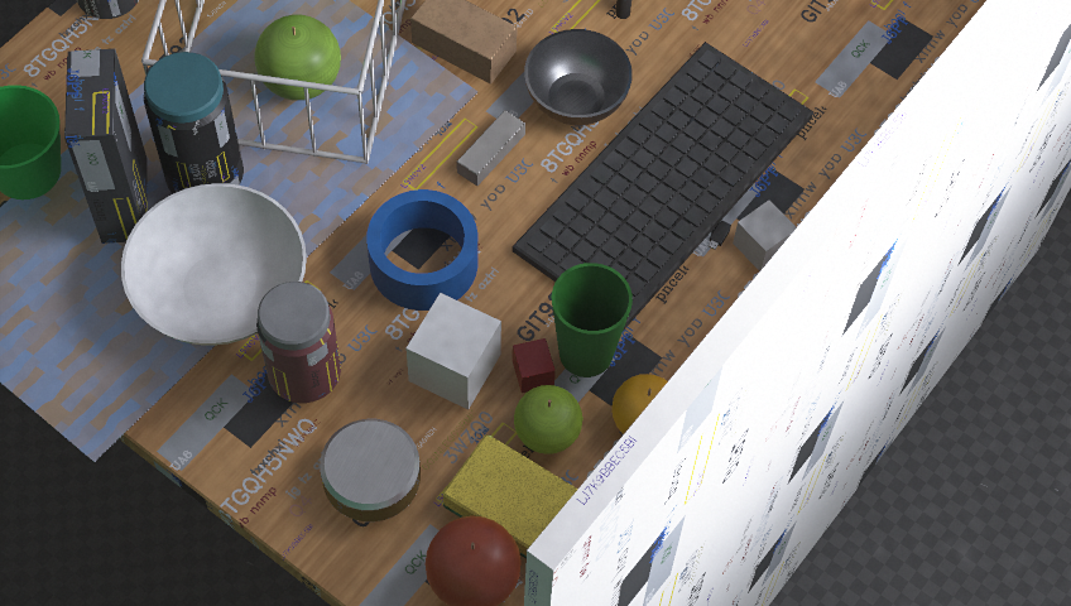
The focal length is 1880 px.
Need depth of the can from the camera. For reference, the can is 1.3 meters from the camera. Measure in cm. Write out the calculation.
Depth ≈ 130.0 cm, as given
No estimate is needed, so the answer is 130.0 cm.
